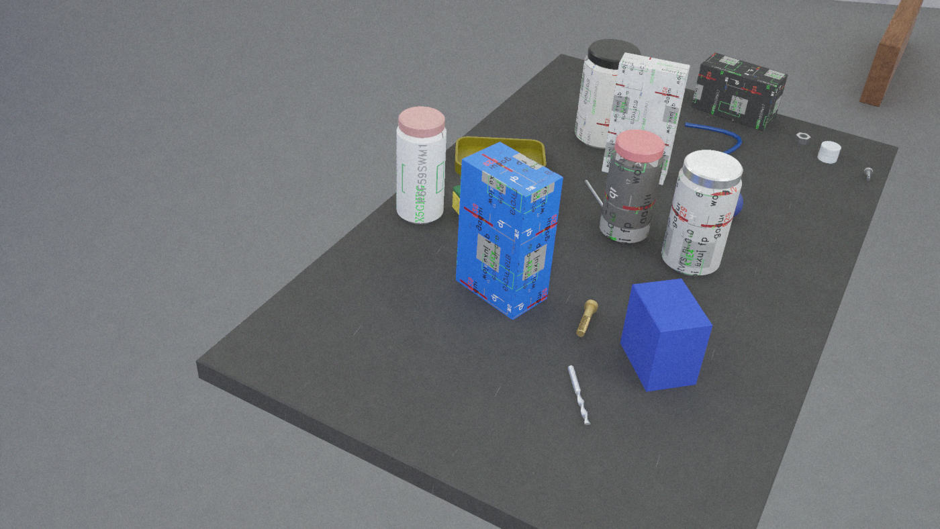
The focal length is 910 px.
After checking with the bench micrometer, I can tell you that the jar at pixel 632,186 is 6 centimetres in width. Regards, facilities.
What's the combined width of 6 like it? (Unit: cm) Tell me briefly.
It works out to 36 centimetres.
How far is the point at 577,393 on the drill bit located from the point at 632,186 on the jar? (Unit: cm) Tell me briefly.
28 centimetres
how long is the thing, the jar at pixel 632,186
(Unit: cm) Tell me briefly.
14 centimetres end to end.
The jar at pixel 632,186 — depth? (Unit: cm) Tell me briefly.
107 centimetres from the camera.
